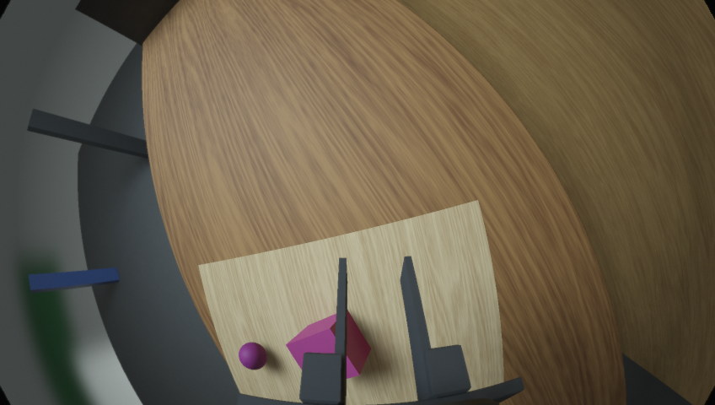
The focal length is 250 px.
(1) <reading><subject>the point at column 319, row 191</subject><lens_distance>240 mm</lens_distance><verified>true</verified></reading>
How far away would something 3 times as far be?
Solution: 720 mm
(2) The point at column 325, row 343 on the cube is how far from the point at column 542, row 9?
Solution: 453 mm
